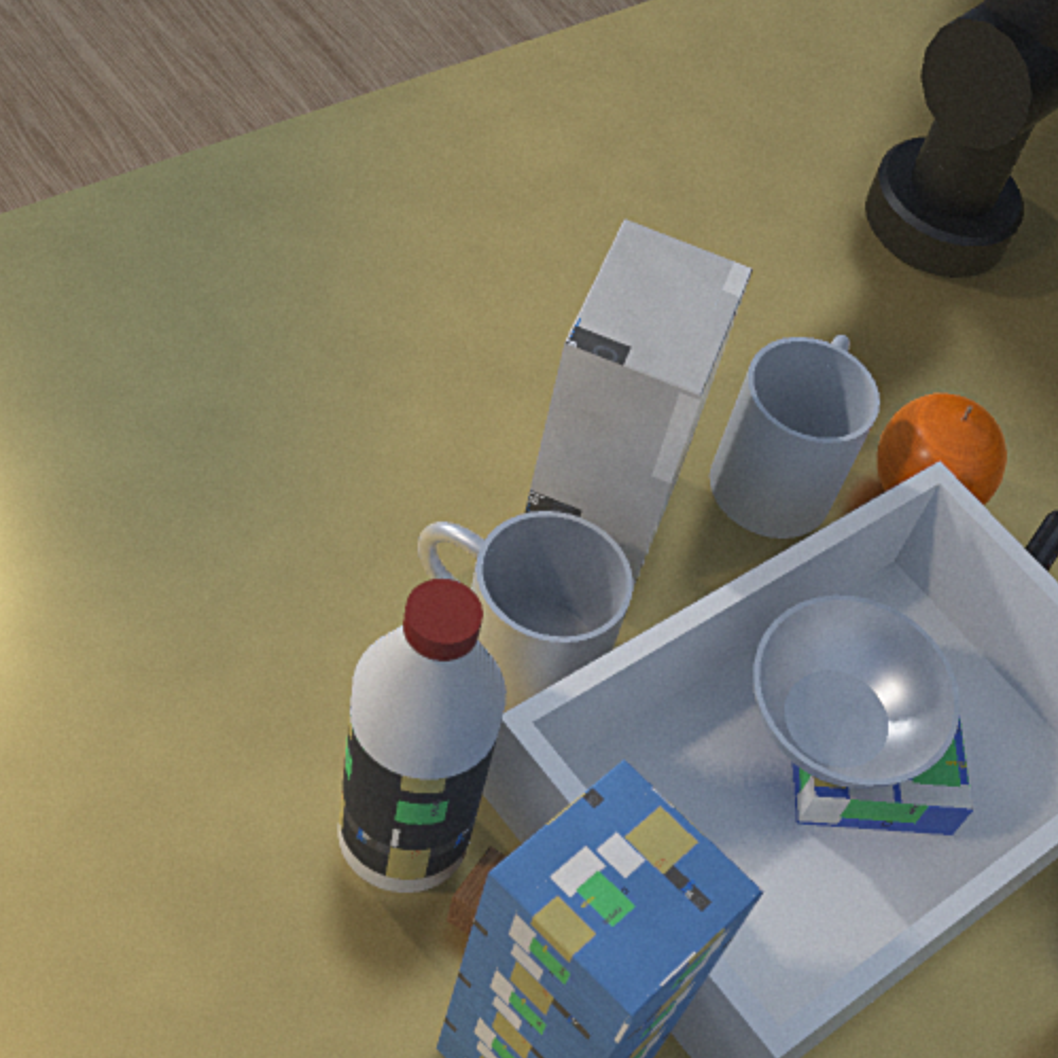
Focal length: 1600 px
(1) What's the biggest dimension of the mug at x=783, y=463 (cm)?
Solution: 11.8 cm.
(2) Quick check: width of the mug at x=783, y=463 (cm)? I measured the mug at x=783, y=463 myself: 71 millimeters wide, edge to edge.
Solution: 7.1 cm.
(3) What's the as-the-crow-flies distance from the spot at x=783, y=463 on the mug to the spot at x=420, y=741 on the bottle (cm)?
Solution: 31.4 cm.
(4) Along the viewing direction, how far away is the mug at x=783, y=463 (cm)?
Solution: 86.5 cm.
